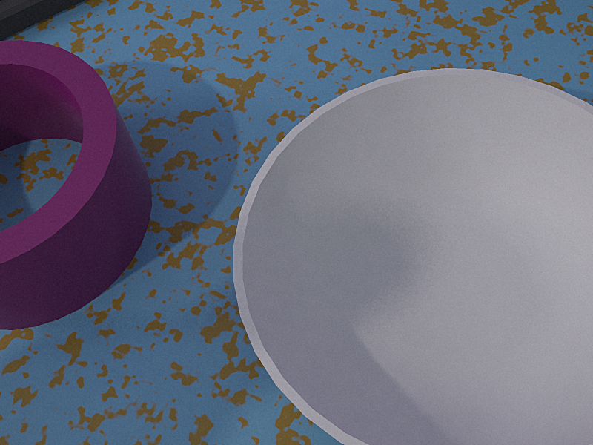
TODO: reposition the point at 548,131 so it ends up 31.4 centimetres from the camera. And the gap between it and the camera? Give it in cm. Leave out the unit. 27.5
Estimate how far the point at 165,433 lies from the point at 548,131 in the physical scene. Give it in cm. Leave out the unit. 17.1
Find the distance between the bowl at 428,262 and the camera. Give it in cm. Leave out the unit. 28.1
